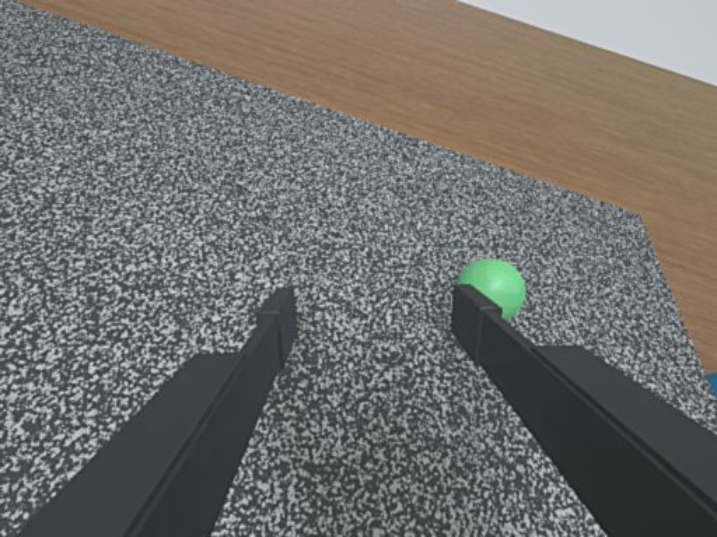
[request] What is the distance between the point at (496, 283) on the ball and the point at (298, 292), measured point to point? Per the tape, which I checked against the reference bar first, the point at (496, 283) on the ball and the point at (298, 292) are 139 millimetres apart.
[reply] That's given as 139 millimetres.
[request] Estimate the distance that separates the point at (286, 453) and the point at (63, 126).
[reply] Straight line: 346 millimetres.
